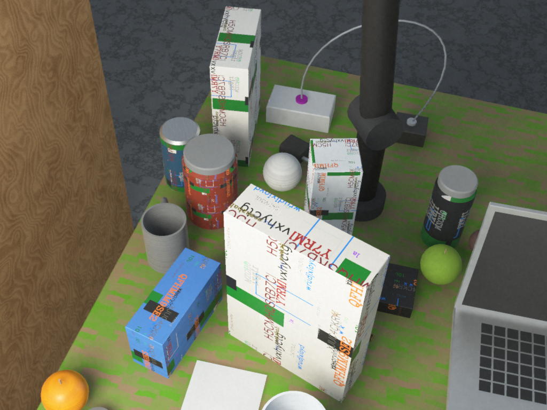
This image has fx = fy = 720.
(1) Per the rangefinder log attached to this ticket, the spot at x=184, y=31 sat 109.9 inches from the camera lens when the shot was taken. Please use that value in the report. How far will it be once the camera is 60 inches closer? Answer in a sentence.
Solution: Going by the figure you gave, it's 49.9 inches.
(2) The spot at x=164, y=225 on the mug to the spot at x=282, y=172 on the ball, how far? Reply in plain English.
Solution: Straight-line distance, the spot at x=164, y=225 on the mug to the spot at x=282, y=172 on the ball: 8.5 inches.
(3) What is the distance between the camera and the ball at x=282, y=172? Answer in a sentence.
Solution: Measured from the camera, the ball at x=282, y=172 is 47.1 inches away.
